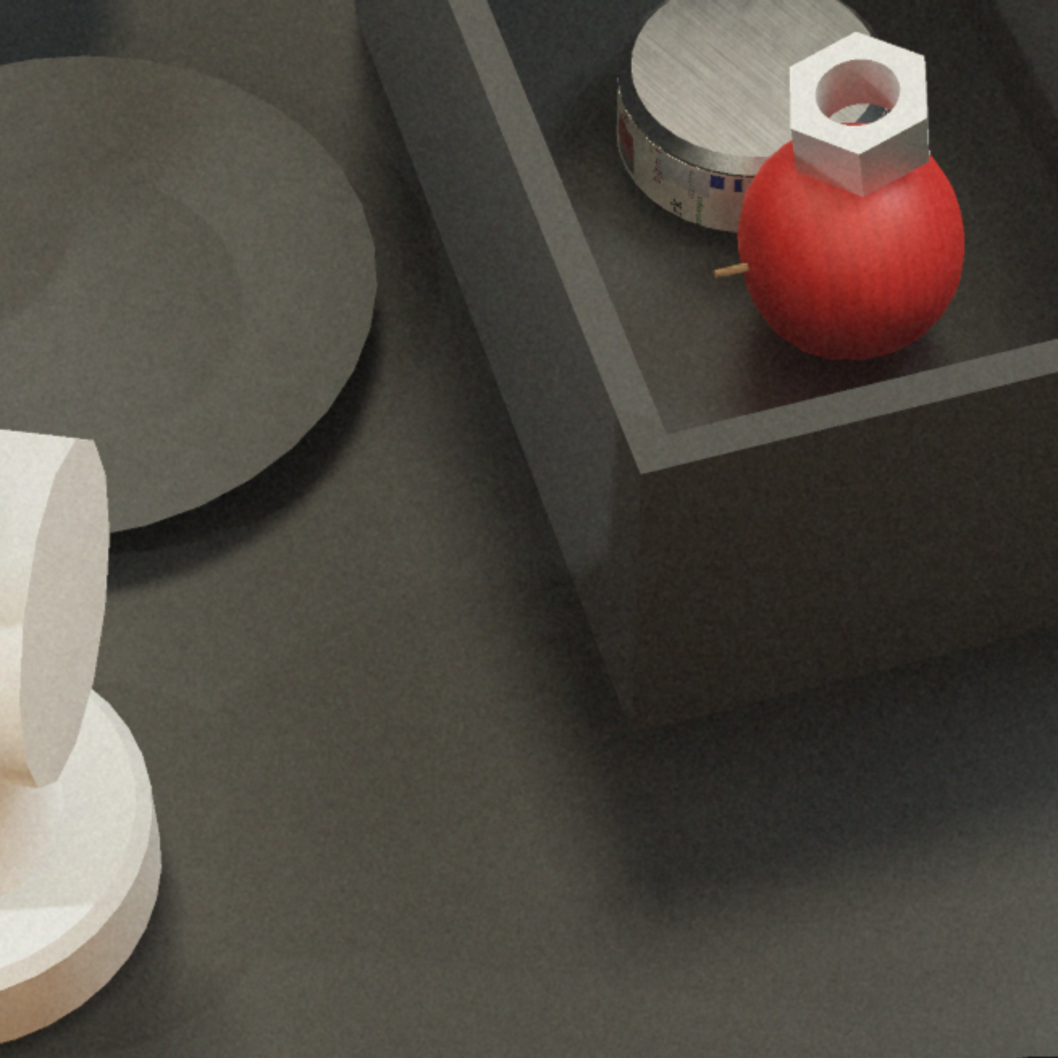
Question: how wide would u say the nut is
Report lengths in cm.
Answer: around 3.8 cm

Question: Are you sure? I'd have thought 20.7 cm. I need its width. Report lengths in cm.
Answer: around 3.8 cm

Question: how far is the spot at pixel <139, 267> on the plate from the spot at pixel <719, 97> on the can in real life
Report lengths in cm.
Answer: around 18.8 cm

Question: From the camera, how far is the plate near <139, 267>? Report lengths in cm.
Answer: around 110 cm

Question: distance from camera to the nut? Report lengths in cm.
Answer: around 99.7 cm

